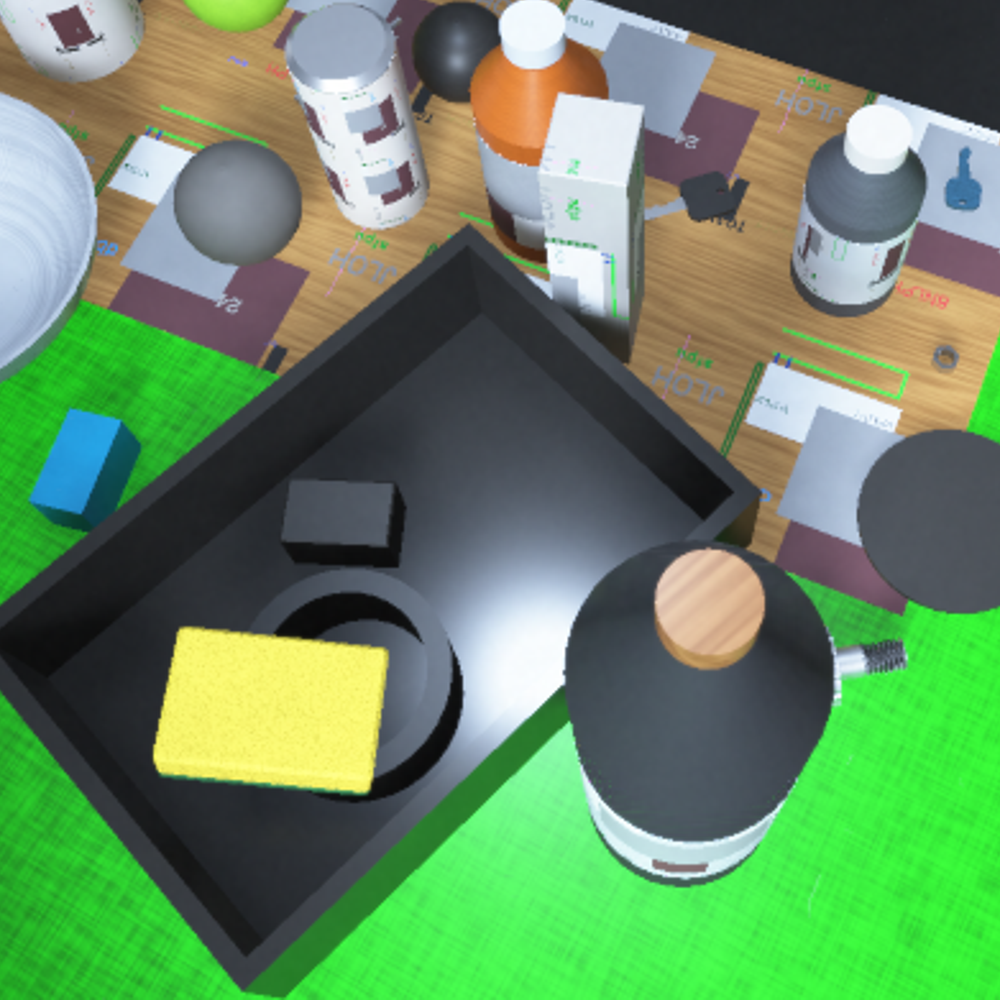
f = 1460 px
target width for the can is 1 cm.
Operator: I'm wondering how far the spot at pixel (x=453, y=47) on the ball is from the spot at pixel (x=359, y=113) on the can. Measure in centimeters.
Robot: 10.9 cm.
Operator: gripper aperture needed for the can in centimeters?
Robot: 4.9 cm.
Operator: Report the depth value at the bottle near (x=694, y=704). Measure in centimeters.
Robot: 42.3 cm.
